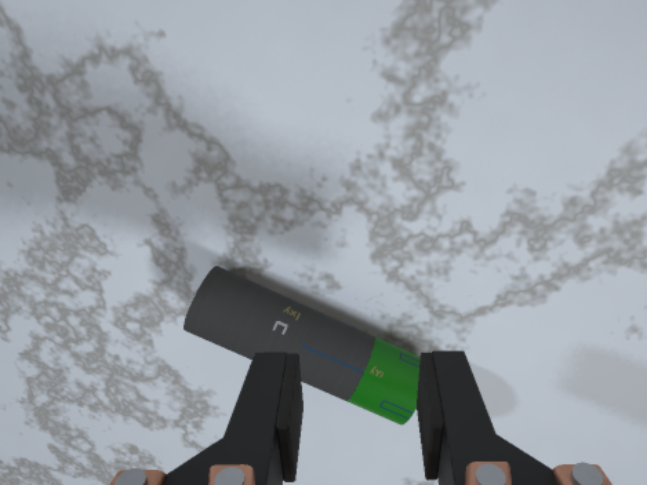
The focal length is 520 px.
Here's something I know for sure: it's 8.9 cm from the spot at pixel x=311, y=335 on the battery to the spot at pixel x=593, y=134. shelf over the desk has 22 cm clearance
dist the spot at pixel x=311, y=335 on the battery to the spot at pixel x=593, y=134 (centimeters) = 8.9
